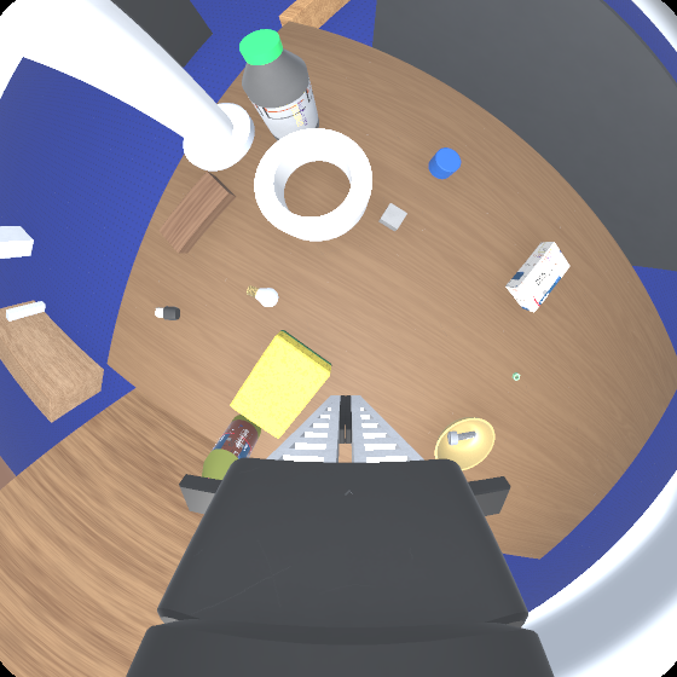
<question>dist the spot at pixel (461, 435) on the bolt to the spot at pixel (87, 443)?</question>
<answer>About 58.5 cm, straight-line.</answer>
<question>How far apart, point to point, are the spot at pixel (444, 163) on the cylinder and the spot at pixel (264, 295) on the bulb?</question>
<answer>About 24.1 cm.</answer>
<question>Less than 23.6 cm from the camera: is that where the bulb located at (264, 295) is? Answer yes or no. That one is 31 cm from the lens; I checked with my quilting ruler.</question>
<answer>No.</answer>
